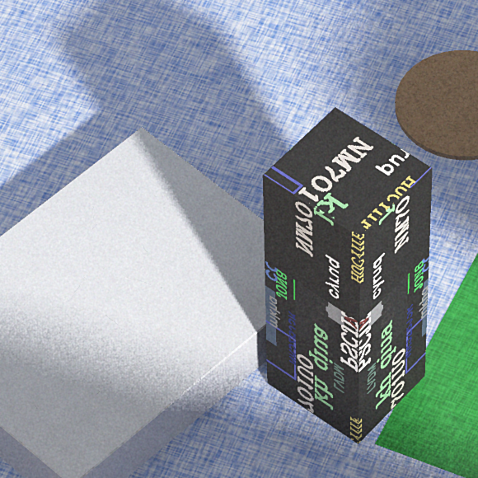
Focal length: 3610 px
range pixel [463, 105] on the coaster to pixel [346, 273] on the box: 1 foot
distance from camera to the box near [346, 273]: 6.6 feet
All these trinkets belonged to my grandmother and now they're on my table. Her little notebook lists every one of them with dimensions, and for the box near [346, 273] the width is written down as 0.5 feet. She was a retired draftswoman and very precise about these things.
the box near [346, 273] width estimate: 0.5 feet
